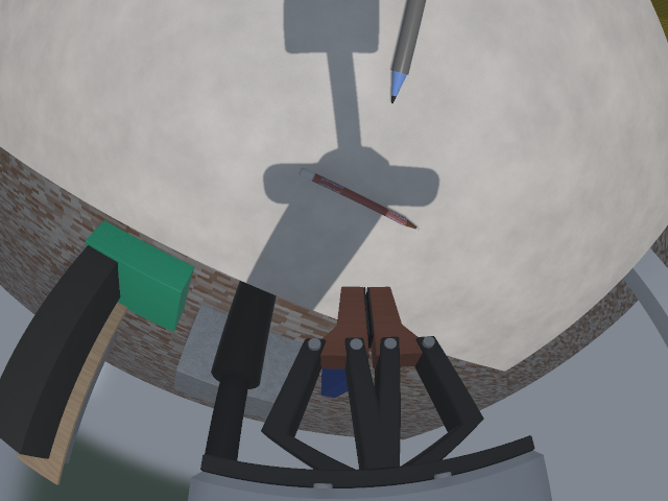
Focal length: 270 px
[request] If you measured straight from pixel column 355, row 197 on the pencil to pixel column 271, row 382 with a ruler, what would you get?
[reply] 1735 mm
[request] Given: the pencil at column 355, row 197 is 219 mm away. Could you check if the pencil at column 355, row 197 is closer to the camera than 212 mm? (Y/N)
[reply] N
